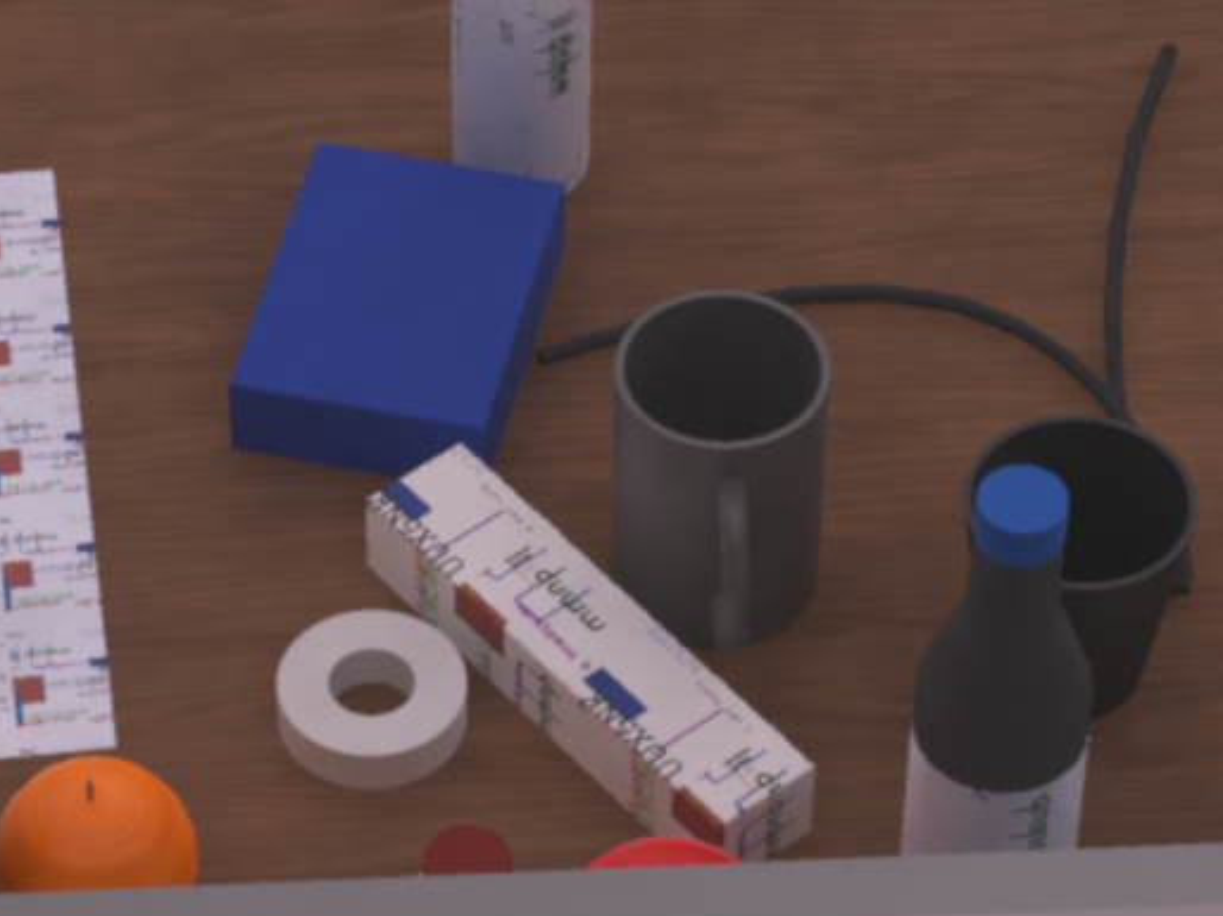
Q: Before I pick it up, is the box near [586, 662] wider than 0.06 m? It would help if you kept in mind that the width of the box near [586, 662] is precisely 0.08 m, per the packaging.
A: Yes.
